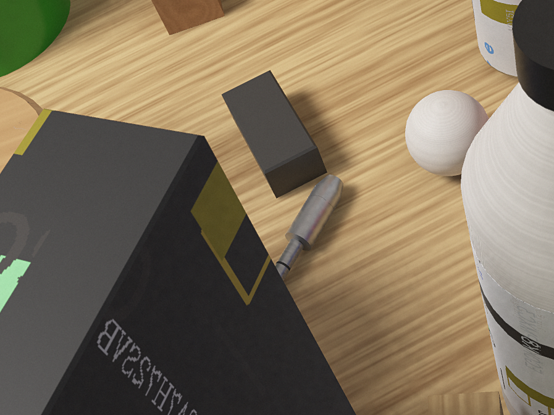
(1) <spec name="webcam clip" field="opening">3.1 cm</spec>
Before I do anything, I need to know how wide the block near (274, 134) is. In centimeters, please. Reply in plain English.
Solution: About 2.5 cm across.
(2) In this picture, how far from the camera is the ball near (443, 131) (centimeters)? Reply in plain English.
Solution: It's 36.7 cm away.
